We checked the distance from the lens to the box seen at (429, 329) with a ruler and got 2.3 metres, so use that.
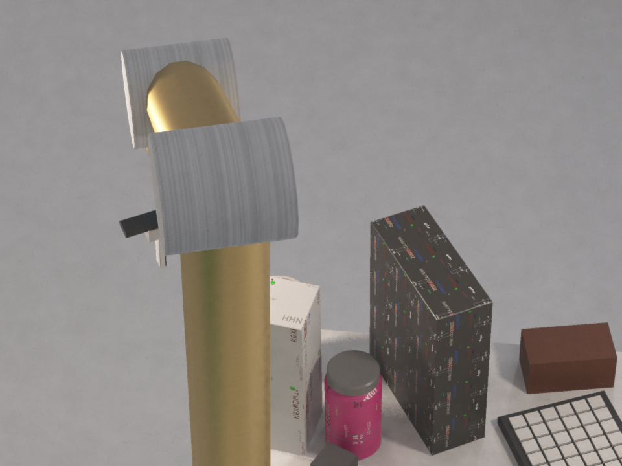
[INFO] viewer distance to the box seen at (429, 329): 2.3 metres
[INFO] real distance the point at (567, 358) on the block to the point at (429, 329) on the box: 0.2 metres
